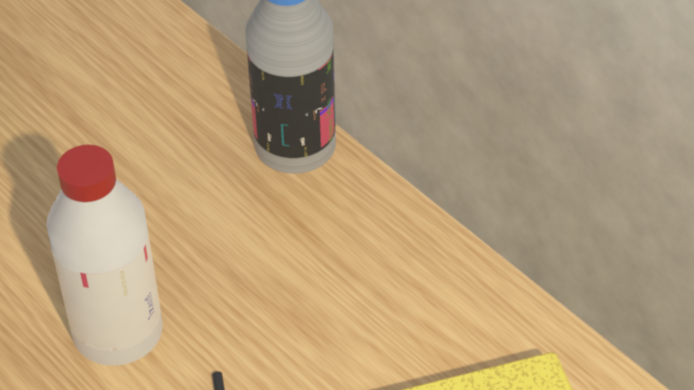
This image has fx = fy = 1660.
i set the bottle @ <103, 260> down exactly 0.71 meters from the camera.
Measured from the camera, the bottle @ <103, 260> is 0.71 meters away.
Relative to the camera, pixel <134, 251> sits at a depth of 0.718 meters.
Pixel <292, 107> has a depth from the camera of 0.807 meters.
